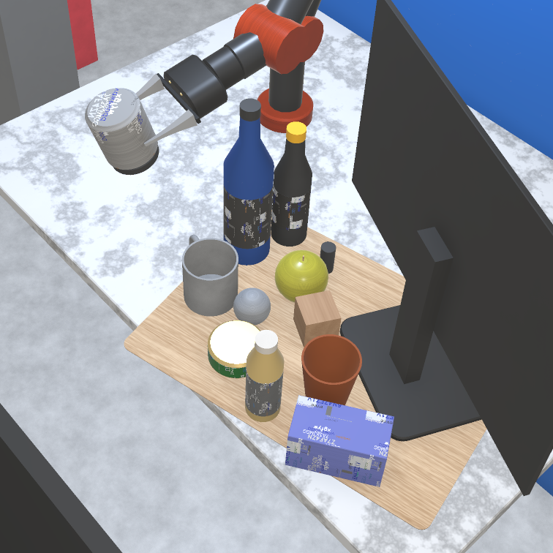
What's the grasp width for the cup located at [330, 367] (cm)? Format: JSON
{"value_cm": 8.1}
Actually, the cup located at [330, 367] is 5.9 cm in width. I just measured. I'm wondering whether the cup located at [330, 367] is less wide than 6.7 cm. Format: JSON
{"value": true}
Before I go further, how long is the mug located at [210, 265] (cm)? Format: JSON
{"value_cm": 8.8}
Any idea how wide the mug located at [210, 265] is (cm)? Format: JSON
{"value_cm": 5.9}
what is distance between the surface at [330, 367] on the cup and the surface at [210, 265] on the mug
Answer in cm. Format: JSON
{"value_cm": 19.5}
